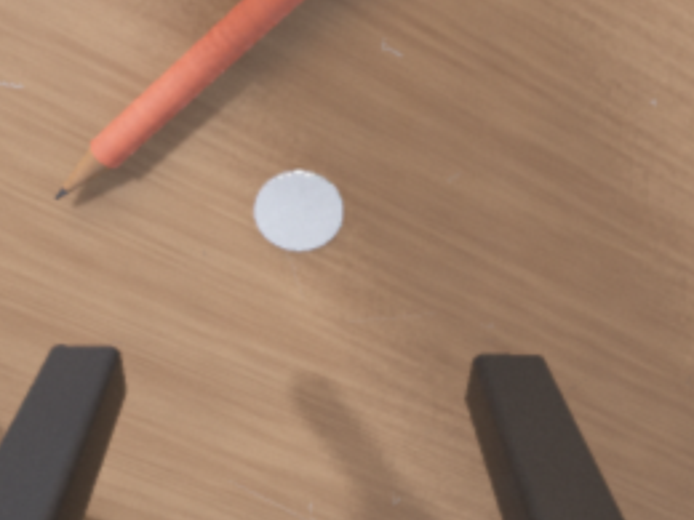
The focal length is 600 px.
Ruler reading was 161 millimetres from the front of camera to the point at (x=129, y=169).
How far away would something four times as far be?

644 millimetres.

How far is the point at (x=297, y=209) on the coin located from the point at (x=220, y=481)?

121 millimetres.

